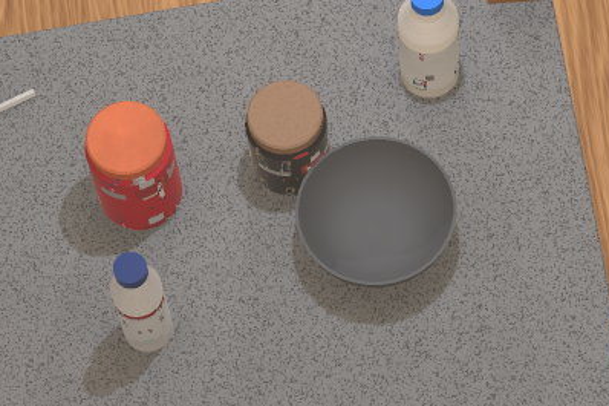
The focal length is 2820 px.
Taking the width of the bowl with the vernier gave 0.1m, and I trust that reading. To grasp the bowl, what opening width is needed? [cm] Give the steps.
Physical span = 10.0 cm (your figure)
There's nothing to calculate: the width is 10.0 cm.
